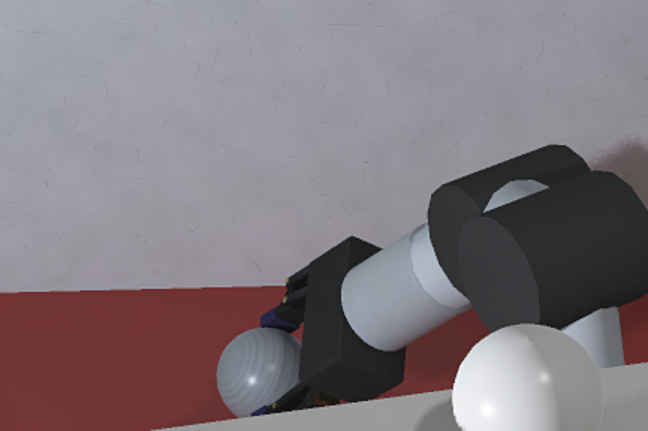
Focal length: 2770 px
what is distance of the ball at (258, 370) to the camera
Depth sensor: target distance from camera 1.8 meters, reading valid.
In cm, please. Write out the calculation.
Depth = 180.0 cm (your figure)
Answer: 180.0 cm
